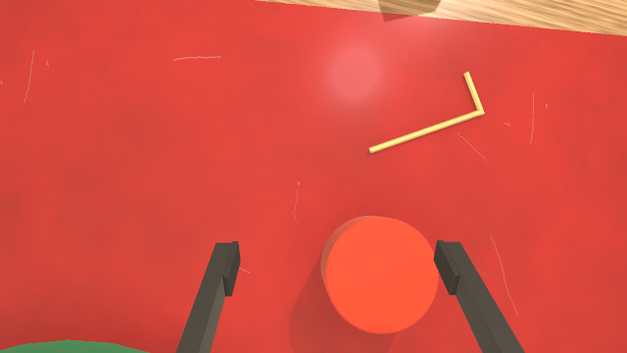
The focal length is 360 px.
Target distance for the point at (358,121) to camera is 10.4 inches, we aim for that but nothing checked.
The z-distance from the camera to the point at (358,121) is 7.8 inches.
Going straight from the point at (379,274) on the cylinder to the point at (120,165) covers 5.6 inches.
